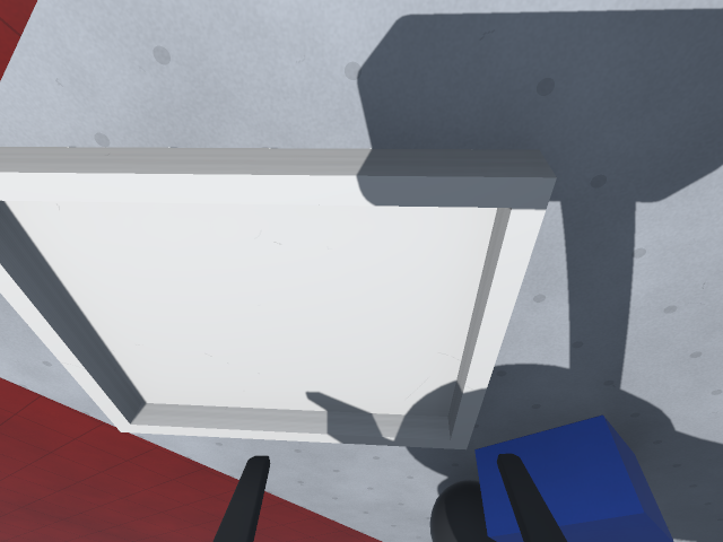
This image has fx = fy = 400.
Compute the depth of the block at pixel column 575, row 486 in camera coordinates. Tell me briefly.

About 0.139 m from the camera.

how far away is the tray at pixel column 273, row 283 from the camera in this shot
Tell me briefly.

About 0.109 m.

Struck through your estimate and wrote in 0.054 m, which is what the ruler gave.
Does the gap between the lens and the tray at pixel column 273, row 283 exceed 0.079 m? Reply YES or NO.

NO

